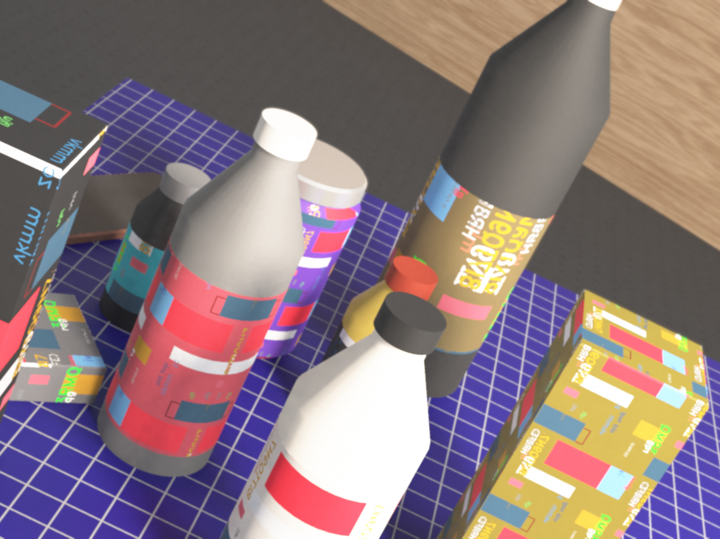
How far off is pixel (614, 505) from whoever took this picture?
66 centimetres
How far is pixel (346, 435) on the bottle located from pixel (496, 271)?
32.4 centimetres
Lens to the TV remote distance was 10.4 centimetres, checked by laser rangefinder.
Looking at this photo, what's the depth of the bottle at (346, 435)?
56.1 centimetres
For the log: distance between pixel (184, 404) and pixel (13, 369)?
9.5 centimetres
